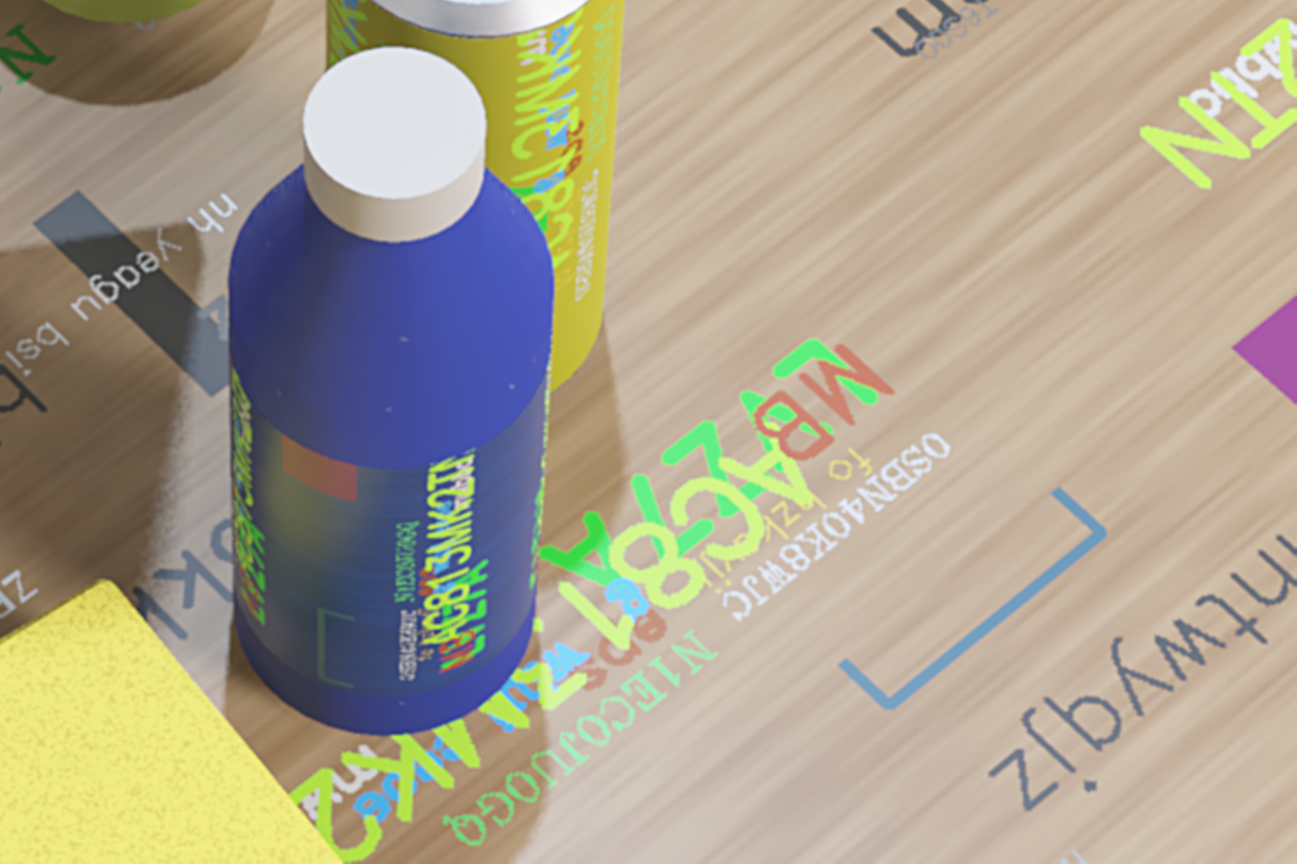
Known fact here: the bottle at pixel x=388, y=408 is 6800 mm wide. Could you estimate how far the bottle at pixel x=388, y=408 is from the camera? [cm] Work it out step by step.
6800 mm can't be right, so I'll go by the picture.
Actual span ≈ 5.5 cm
Edges: (229, 391), (548, 391)
Span in pixels = 548 - 229 = 319 px
Focal length ≈ 6610 px
Depth = focal length · actual span / span in pixels = 6610 · 5.5 / 319 = 114.0 cm
